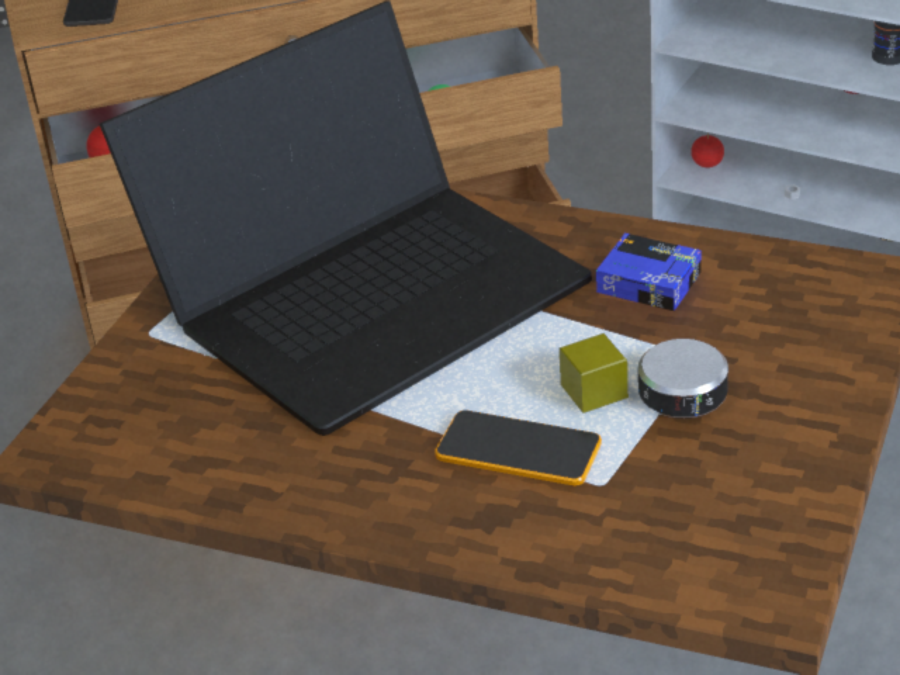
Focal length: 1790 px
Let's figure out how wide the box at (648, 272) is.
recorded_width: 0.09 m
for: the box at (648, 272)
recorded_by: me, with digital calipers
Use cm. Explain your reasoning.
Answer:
True span = 9.0 cm (as stated)
No estimate is needed, so the answer is 9.0 cm.
